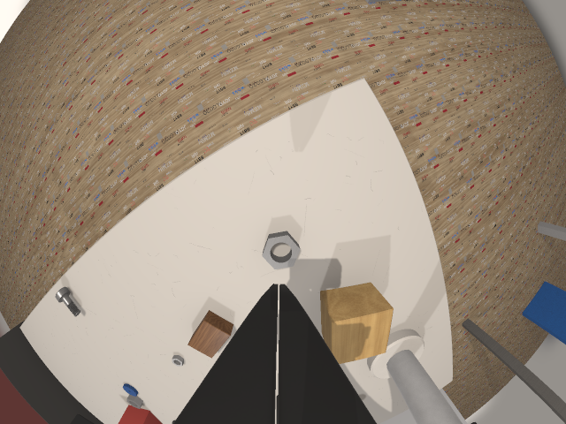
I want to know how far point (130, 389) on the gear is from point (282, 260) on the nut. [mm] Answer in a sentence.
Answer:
As the crow flies, point (130, 389) on the gear to point (282, 260) on the nut is 425 mm.
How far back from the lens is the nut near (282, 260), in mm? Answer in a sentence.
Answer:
The nut near (282, 260) sits 214 mm from the camera.
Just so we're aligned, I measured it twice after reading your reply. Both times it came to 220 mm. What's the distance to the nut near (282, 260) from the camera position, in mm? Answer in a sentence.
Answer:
The depth of the nut near (282, 260) is 220 mm.
